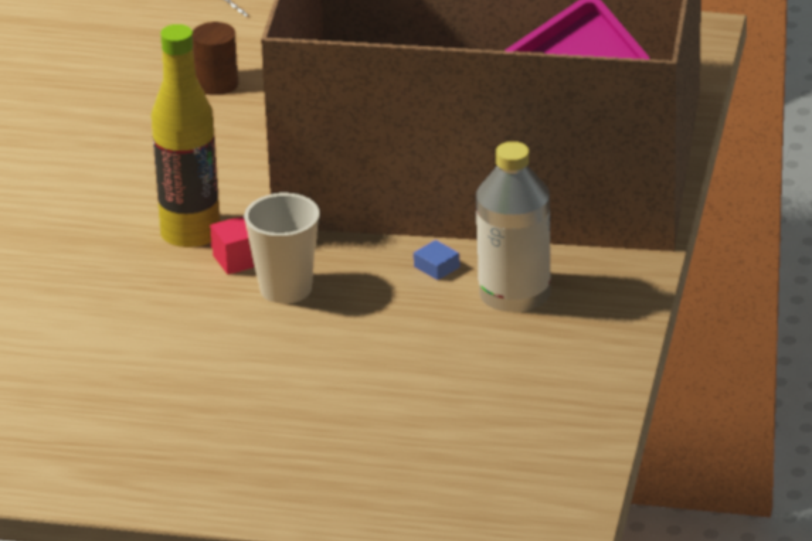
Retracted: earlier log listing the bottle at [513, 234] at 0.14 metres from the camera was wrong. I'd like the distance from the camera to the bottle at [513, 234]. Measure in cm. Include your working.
Physical span ≈ 6.7 cm
Edges: (478, 227), (549, 226)
Span in pixels = sqrt((549 - 478)^2 + (227 - 226)^2) = 71 px
Focal length ≈ 3930 px
Distance = focal length * physical span / span in pixels = 3930 * 6.7 / 71 = 370.9 cm
